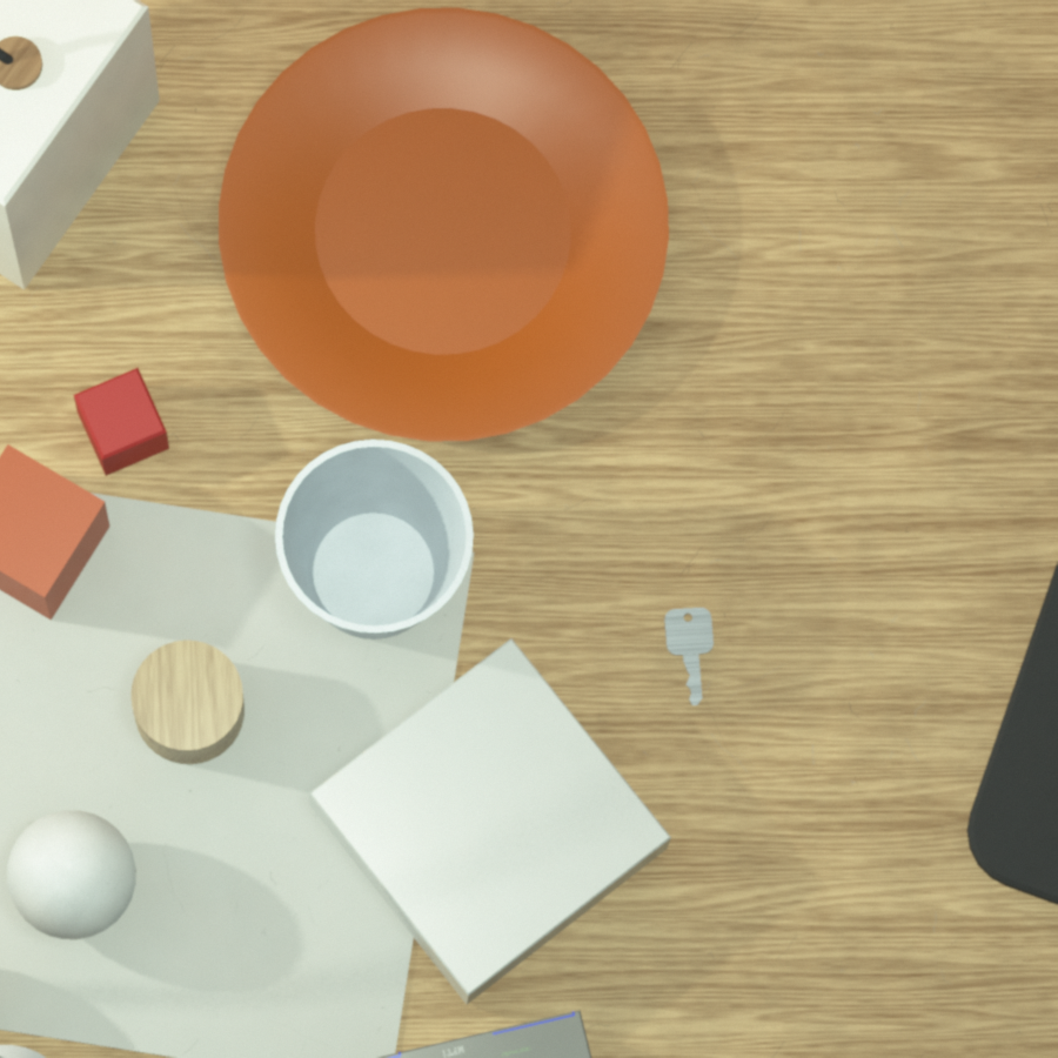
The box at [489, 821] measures 0.12 meters across.
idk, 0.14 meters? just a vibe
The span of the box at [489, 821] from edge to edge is 0.12 meters.
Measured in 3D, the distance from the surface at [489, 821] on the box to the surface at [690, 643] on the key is 0.13 meters.
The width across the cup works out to 0.09 meters.
